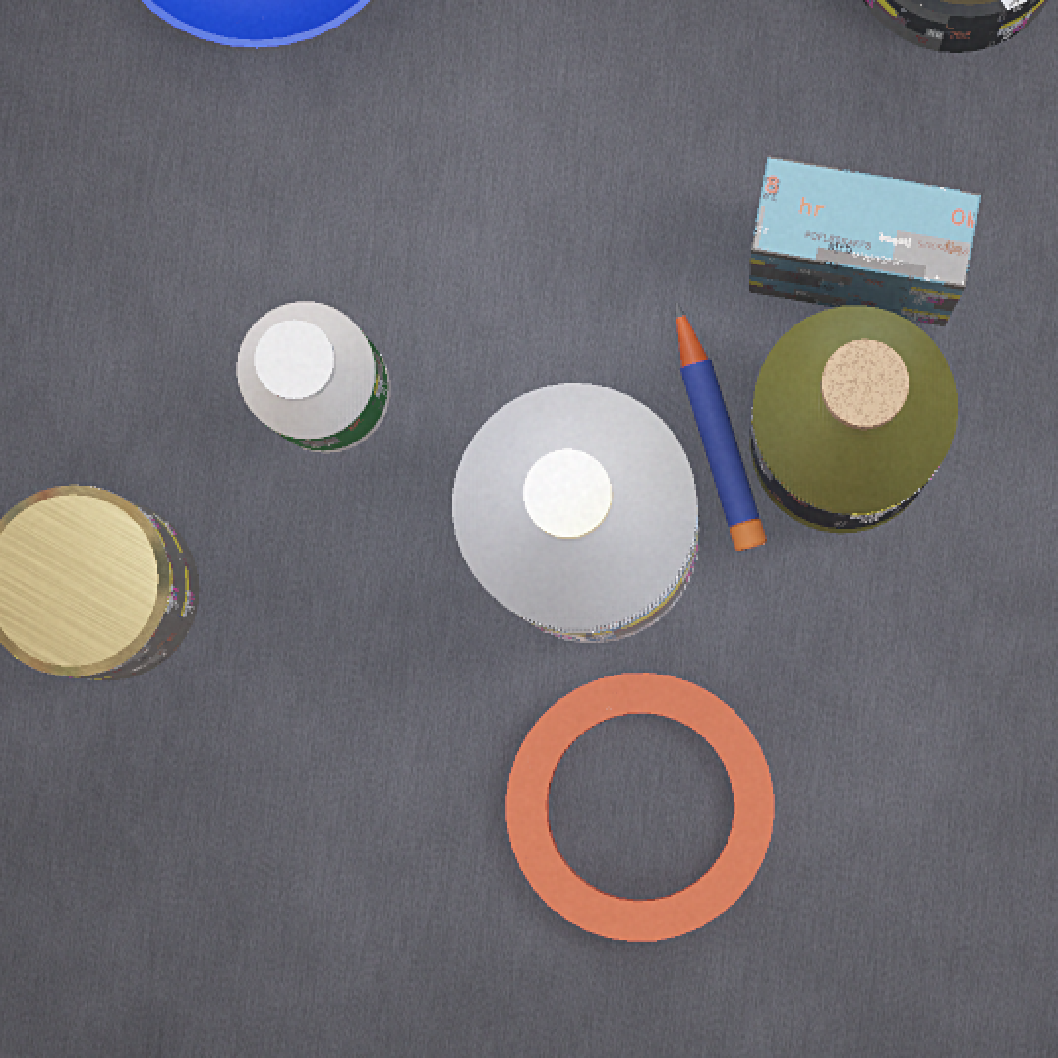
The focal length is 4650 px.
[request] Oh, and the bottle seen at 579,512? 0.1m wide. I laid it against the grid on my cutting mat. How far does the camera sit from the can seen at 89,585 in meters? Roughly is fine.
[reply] About 2.1m.
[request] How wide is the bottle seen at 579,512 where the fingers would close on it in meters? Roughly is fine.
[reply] 0.1m.
